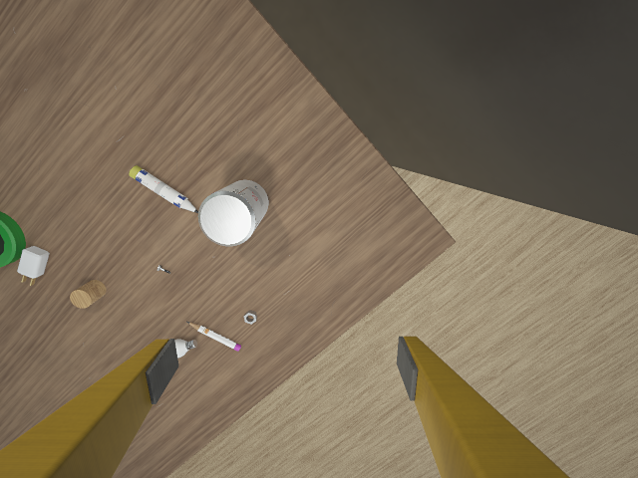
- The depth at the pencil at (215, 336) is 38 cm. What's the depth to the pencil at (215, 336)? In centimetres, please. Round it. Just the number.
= 38
